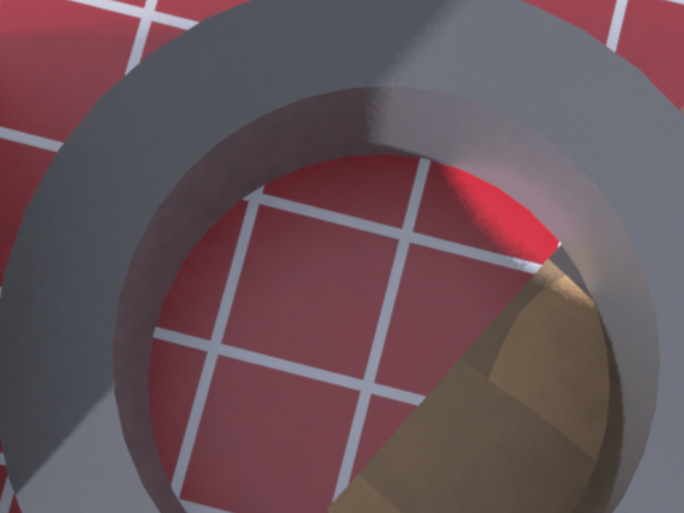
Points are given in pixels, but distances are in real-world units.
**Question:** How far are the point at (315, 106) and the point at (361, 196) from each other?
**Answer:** 4.3 centimeters

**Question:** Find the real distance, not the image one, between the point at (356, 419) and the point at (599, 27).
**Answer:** 7.9 centimeters

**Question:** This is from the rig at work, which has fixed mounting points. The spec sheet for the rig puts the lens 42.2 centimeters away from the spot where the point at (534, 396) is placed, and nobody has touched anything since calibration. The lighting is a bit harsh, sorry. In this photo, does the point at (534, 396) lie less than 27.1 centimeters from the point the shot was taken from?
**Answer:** Nope

